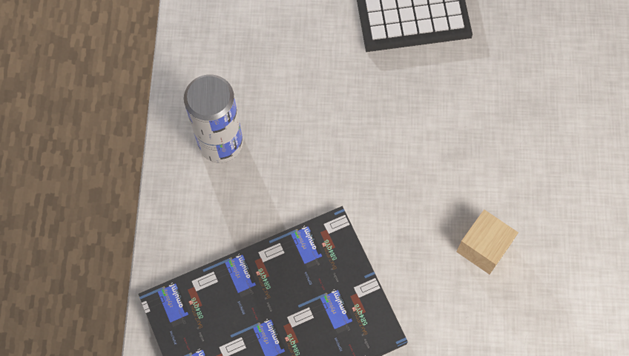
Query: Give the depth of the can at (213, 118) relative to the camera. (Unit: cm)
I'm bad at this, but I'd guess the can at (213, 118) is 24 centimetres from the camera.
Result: 103.3
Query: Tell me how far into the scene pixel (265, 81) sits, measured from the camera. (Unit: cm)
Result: 119.1
